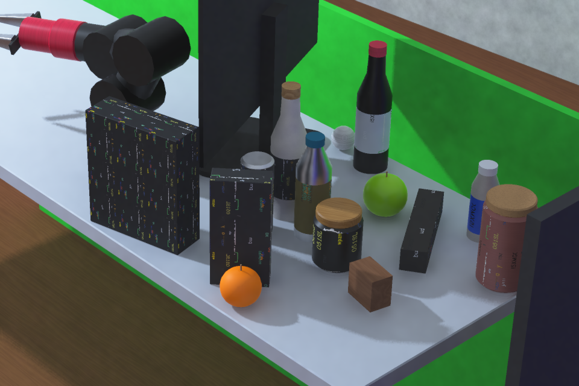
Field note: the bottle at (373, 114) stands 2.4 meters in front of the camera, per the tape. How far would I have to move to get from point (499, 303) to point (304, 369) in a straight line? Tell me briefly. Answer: 0.3 meters
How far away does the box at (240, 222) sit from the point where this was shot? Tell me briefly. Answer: It's 2.1 meters away.
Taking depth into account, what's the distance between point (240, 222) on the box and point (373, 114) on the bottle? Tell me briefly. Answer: 0.4 meters
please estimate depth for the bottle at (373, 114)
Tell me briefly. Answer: From what you told me, 2.4 meters.
